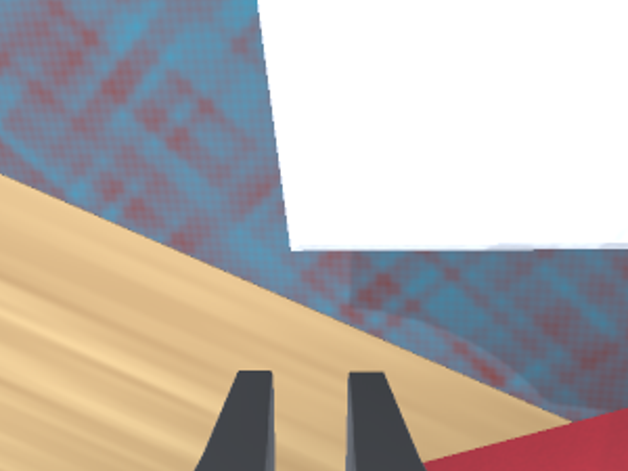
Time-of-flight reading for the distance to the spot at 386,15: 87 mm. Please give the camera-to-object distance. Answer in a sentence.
The camera sees the spot at 386,15 at a depth of 87 mm.

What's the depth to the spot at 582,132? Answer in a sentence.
Measured from the camera, the spot at 582,132 is 89 mm away.

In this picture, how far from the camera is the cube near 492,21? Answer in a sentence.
The distance from the camera to the cube near 492,21 is 85 mm.

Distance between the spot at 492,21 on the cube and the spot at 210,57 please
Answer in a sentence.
The distance from the spot at 492,21 on the cube to the spot at 210,57 is 65 mm.

